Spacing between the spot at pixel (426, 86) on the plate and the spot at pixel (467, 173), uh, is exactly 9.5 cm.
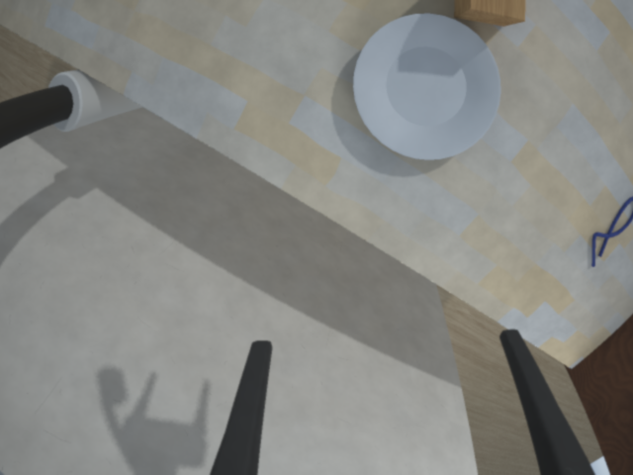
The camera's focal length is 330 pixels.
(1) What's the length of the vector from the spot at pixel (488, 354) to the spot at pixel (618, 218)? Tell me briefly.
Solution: I get 119.9 cm.
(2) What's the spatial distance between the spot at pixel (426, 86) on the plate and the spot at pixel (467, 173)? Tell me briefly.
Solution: The stated value is 9.5 cm.
